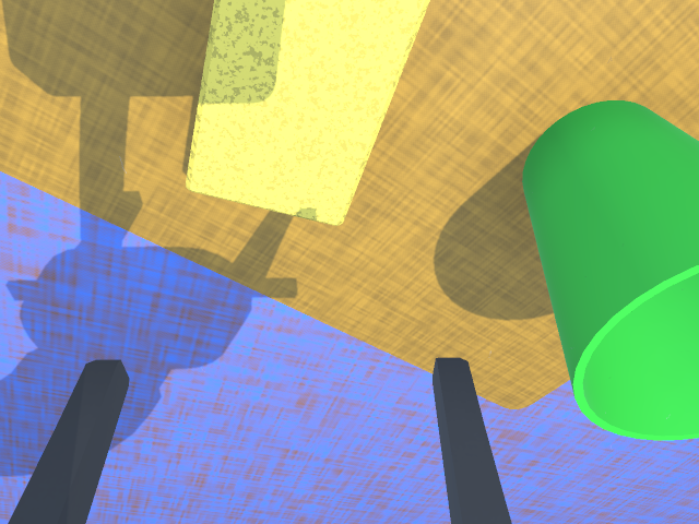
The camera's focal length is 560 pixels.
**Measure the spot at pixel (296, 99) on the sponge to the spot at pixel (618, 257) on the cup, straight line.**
Roughly 11.5 cm.

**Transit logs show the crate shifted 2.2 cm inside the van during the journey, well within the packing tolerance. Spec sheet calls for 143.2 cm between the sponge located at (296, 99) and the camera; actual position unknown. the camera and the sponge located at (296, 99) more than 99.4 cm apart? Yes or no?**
No

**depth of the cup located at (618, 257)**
Roughly 16.6 cm.

